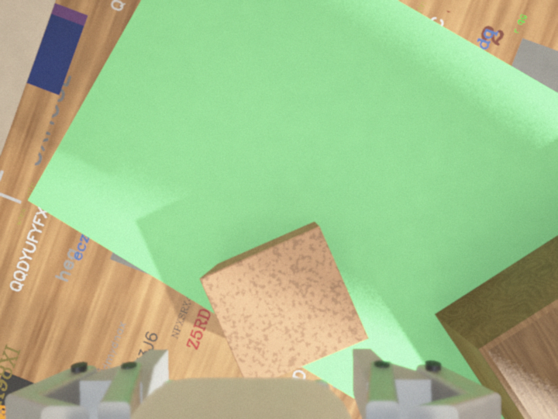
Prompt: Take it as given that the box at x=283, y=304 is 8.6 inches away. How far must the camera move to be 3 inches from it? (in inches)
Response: 5.6

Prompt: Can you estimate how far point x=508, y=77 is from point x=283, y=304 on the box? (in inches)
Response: 8.5

